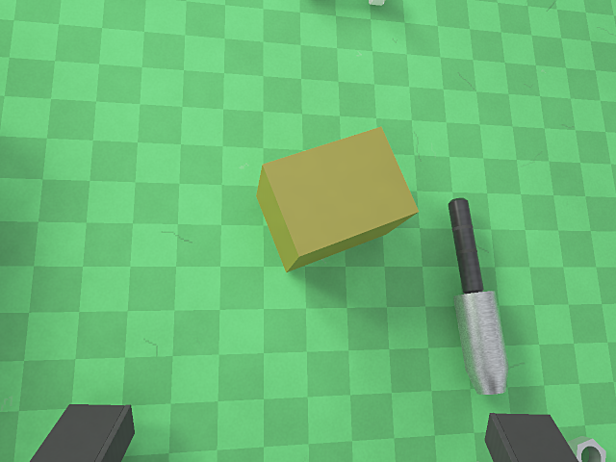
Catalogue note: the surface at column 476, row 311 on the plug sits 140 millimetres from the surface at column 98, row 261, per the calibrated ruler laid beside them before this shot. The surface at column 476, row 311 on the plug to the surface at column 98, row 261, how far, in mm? 140 millimetres
